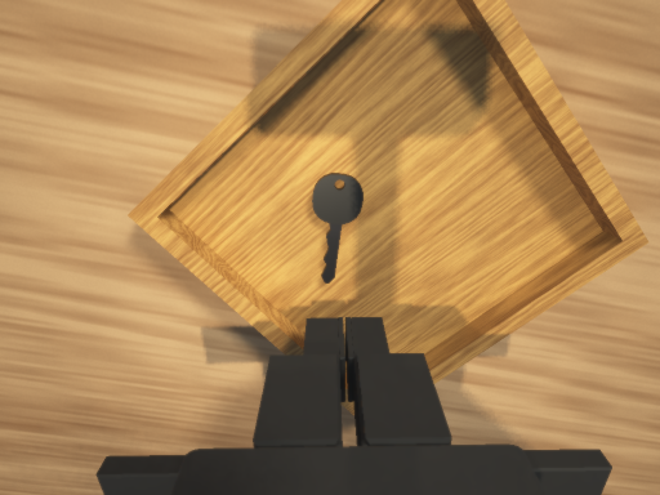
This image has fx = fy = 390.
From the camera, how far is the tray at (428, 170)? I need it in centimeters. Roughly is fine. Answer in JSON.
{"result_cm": 15}
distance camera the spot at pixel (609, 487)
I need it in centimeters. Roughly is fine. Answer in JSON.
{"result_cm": 23}
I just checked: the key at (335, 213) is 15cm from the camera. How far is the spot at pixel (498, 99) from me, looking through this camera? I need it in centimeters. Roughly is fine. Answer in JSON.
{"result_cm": 14}
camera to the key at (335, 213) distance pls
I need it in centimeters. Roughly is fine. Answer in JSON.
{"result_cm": 15}
